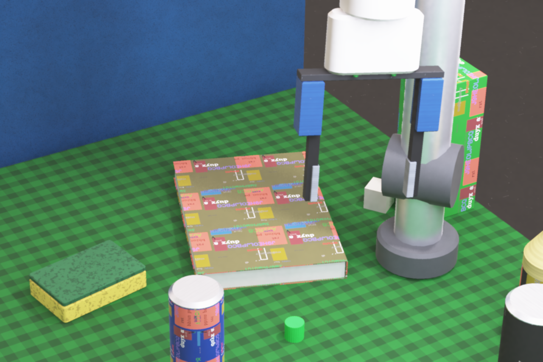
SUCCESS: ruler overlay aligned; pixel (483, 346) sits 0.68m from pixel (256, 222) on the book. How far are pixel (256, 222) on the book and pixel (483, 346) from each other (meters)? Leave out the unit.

0.68

